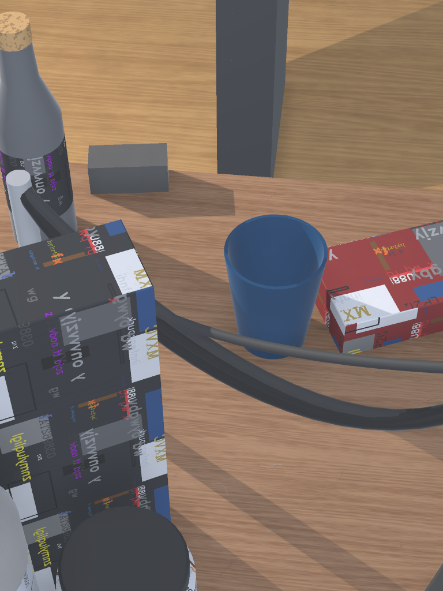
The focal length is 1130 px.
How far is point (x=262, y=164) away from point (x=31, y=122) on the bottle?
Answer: Estimated: 126.5cm.
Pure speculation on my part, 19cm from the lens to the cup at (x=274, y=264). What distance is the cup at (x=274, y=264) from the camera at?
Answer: I'd estimate 96.2cm.
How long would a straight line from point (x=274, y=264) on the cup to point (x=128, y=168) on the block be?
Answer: 19.9cm or so.
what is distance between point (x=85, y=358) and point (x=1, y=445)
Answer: Somewhere around 8cm.
